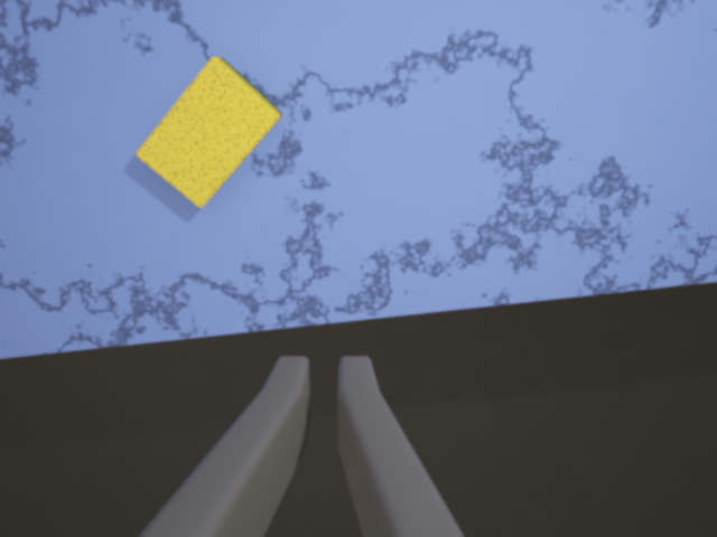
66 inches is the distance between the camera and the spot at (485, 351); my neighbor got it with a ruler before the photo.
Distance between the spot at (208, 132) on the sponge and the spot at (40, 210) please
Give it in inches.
It comes to 9 inches.

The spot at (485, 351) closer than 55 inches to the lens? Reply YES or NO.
NO.

